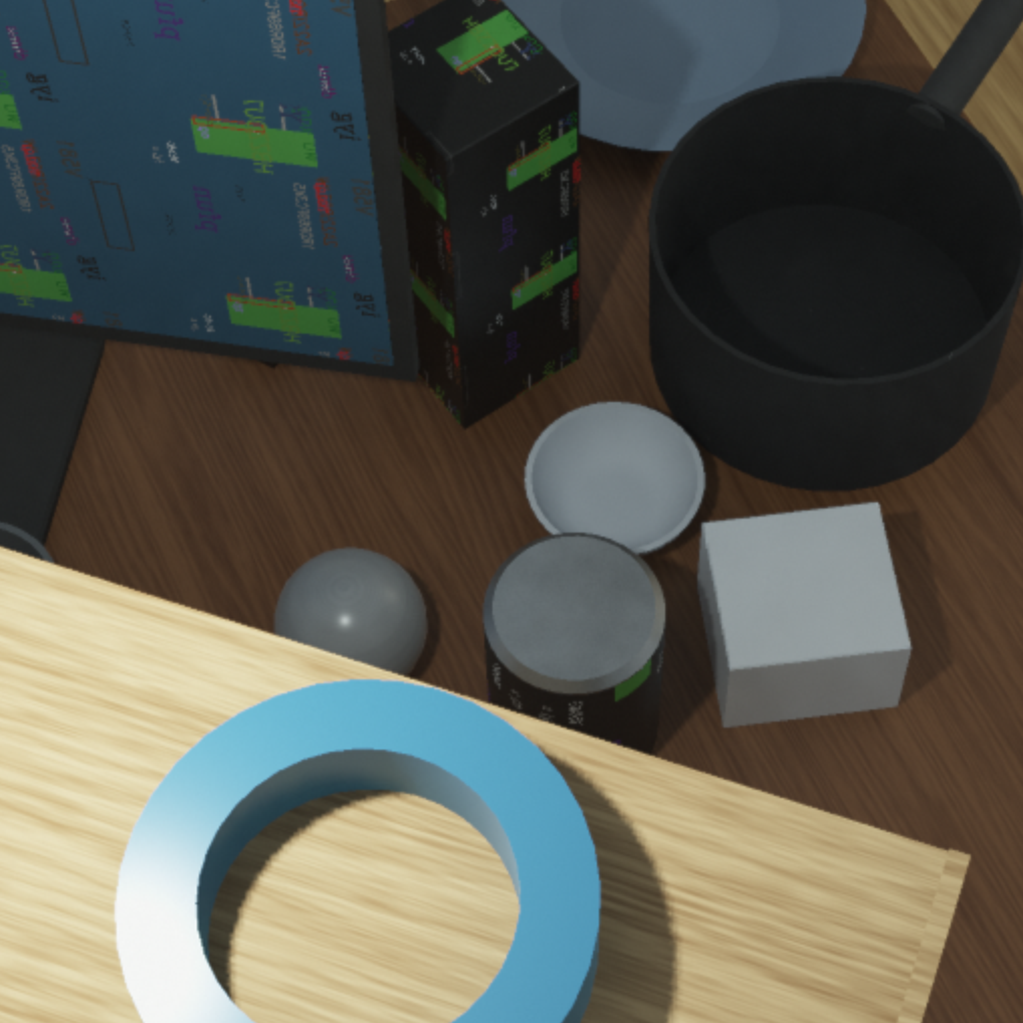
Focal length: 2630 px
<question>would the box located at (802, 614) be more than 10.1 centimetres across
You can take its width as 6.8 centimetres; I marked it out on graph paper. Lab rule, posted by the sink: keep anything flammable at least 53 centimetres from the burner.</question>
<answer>no</answer>
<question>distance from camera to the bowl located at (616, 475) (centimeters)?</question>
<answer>99.8 centimetres from the camera.</answer>
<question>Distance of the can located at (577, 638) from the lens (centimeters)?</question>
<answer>86.5 centimetres from the camera.</answer>
